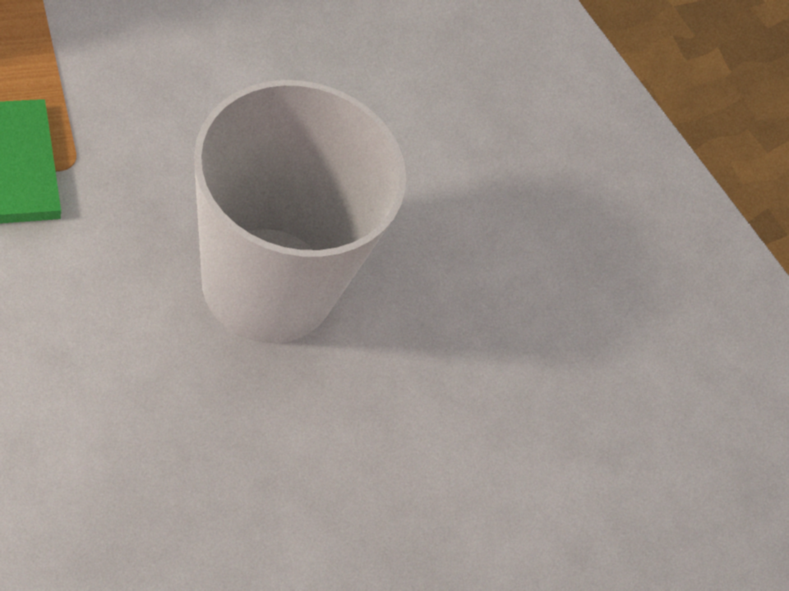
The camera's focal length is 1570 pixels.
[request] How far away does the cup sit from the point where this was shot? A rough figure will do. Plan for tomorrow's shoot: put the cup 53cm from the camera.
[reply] 73cm
